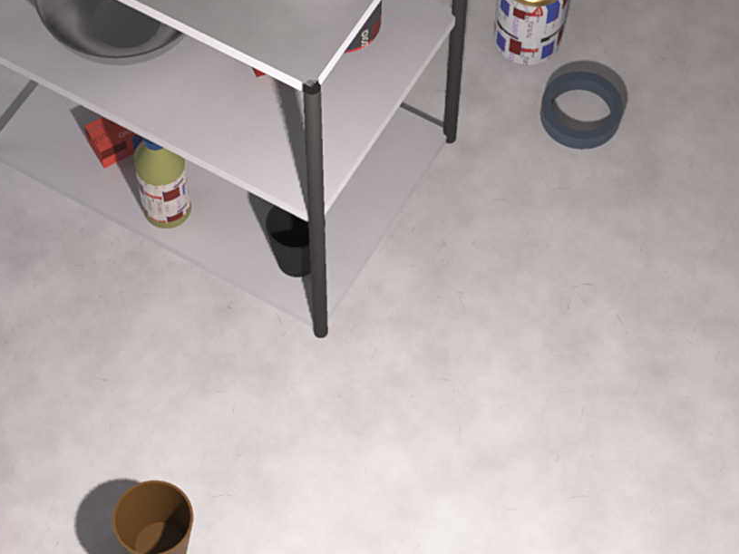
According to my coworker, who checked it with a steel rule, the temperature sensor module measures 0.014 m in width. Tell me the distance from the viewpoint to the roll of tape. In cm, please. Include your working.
True span ≈ 9.9 cm
Edges: (540, 110), (621, 110)
Span in the image = 621 − 540 = 81 px
Focal length ≈ 1970 px
Distance from the camera = focal length × true span ÷ span in the image = 1970 × 9.9 ÷ 81 = 240.8 cm
